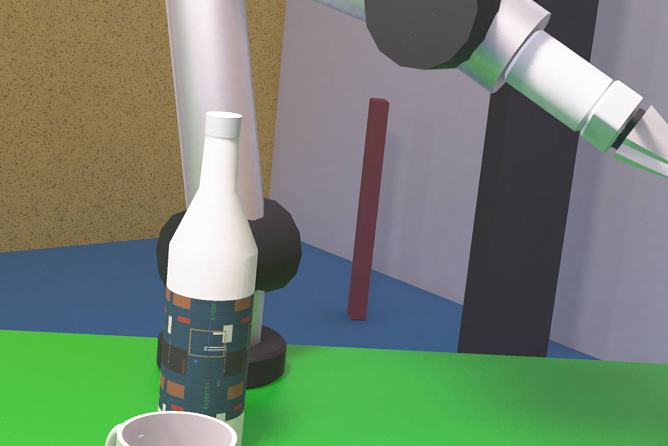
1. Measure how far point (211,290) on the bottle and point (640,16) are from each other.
2.591 meters or so.
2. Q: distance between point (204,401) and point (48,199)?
3.176 meters or so.
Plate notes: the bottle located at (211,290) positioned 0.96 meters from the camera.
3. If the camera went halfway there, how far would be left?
That would be 0.48 meters.
